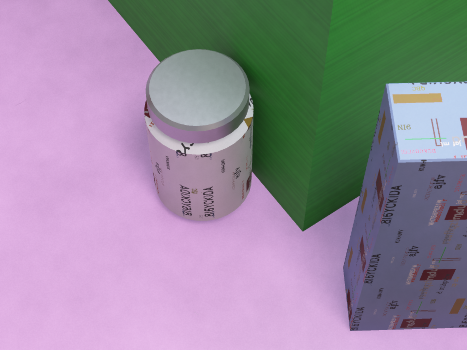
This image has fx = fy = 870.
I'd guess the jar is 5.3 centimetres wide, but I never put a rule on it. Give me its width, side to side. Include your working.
Depth ≈ 47.6 cm
Endpoints: (147, 135), (252, 135)
Span in the image = 252 - 147 = 105 px
Real span = depth * span in the image / focal length = 47.6 * 105 / 870 = 5.7 cm
